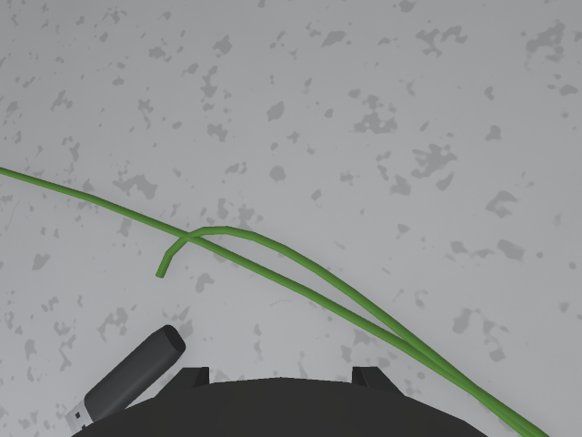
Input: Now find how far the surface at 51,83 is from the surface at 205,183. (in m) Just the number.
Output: 0.108
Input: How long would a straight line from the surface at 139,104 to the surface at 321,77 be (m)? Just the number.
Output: 0.085
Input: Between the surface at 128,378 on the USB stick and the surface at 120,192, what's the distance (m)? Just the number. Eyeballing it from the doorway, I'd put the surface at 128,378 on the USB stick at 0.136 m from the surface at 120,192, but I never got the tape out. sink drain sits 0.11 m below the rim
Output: 0.076
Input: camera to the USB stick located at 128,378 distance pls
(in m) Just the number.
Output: 0.113
